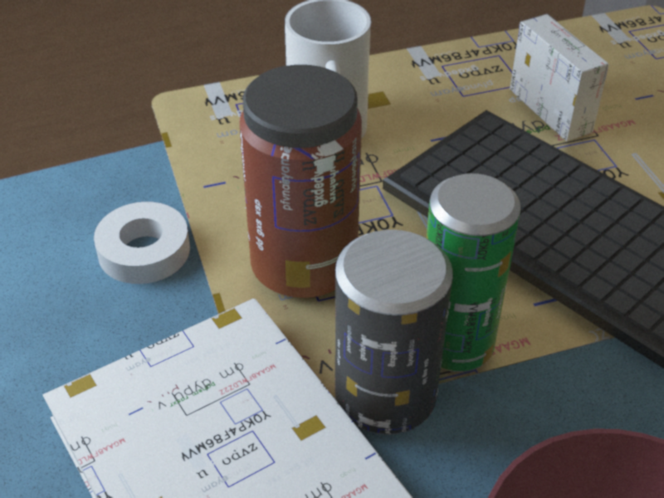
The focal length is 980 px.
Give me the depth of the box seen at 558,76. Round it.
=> around 81 cm
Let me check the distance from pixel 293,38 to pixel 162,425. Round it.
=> around 32 cm
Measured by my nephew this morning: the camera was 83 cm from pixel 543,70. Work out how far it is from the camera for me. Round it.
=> 83 cm
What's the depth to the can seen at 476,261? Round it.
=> around 58 cm
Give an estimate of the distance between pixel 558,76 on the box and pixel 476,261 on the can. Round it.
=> around 30 cm
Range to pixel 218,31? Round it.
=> around 262 cm
